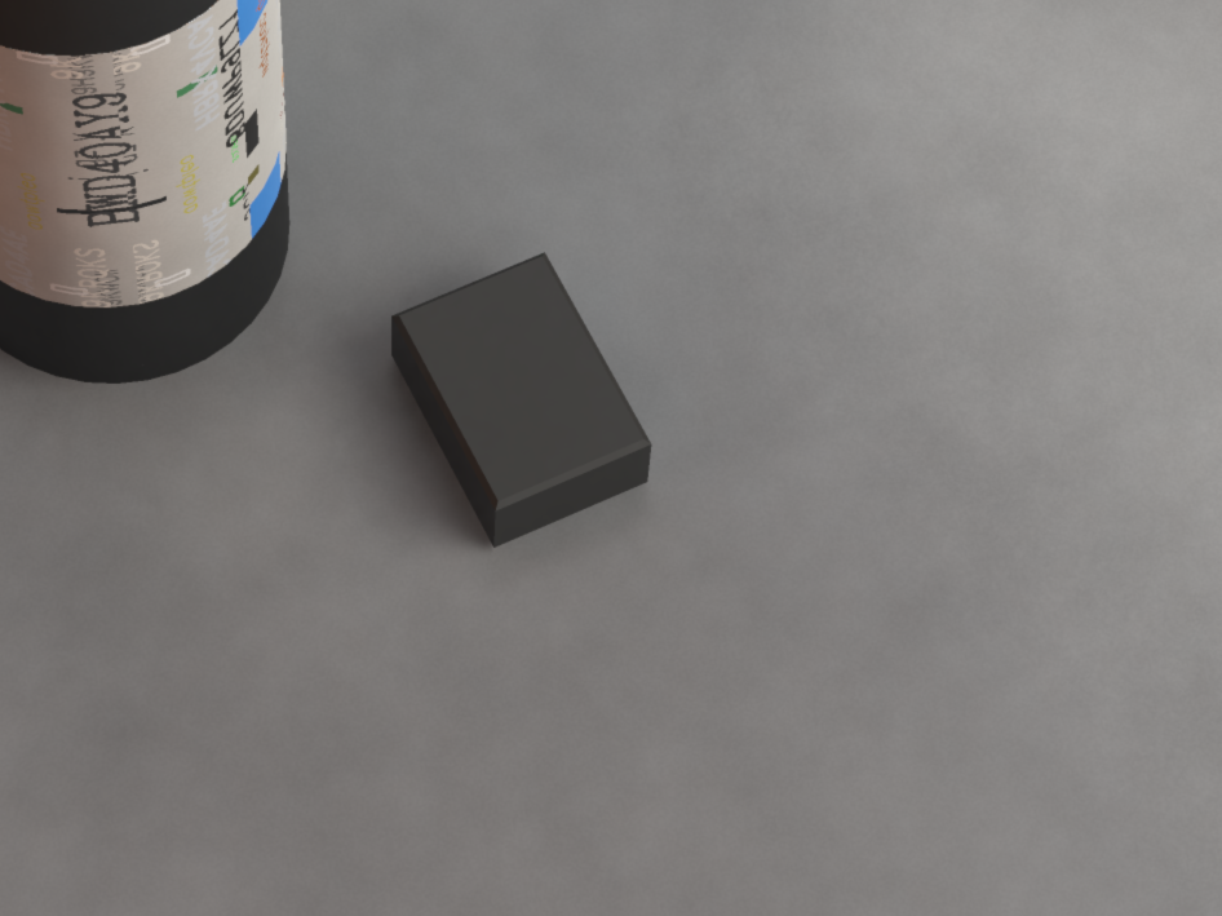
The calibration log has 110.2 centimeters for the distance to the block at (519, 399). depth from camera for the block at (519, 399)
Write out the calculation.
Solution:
Distance from the camera ~ 110.2 cm (your figure)
So the depth is 110.2 cm.
